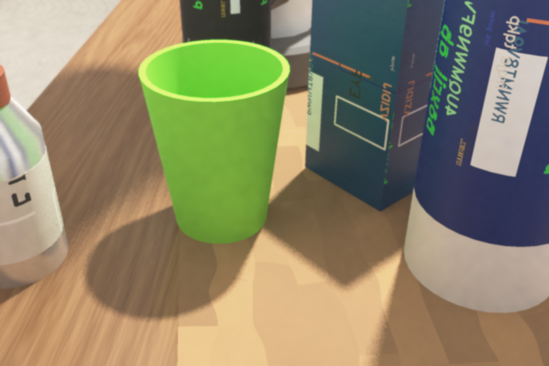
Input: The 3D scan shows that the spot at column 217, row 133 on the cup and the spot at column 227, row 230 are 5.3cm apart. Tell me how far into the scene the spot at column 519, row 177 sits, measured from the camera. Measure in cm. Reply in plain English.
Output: The spot at column 519, row 177 is at a depth of 20.9cm.
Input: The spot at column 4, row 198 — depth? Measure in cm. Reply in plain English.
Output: The distance from the camera to the spot at column 4, row 198 is 23cm.
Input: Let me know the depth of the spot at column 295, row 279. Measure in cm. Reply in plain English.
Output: In camera coordinates, the spot at column 295, row 279 has a depth of 25.8cm.
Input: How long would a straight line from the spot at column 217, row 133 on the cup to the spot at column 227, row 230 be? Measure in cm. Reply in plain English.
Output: A string stretched from the spot at column 217, row 133 on the cup to the spot at column 227, row 230 would measure 5.3cm.
